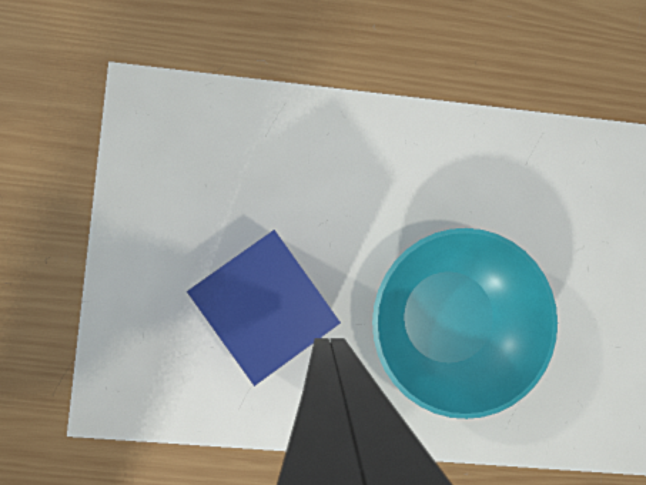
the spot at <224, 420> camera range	0.283 m
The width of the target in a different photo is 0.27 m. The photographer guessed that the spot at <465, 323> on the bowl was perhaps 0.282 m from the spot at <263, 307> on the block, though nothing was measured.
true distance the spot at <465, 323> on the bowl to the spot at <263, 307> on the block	0.138 m
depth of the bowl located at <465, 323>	0.296 m
